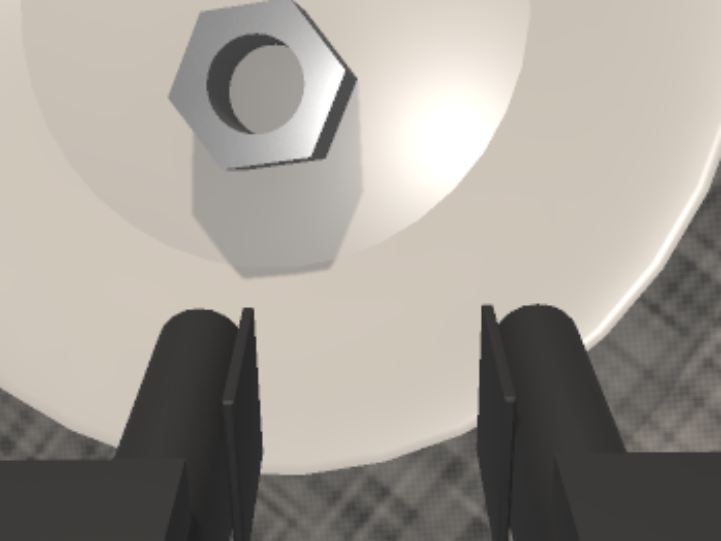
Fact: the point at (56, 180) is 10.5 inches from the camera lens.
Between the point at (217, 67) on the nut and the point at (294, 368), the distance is 3 inches.
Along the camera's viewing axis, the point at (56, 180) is 10.5 inches out.
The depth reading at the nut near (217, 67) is 9.7 inches.
